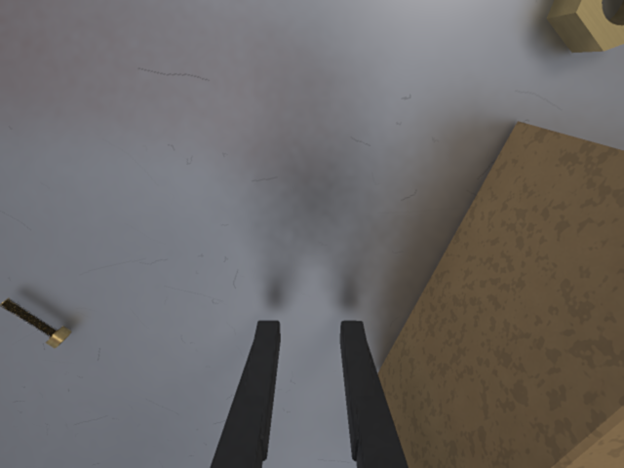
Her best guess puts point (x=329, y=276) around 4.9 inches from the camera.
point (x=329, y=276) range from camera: 4.4 inches
